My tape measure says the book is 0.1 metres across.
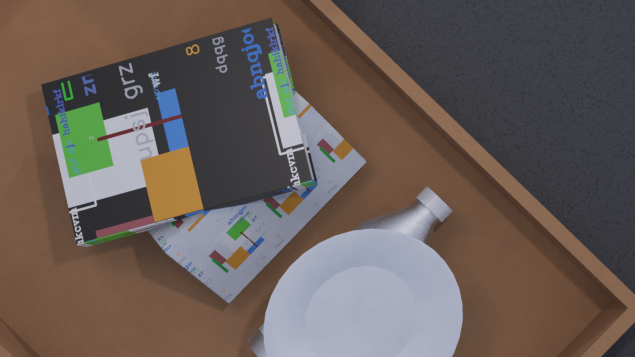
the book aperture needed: 0.1 metres
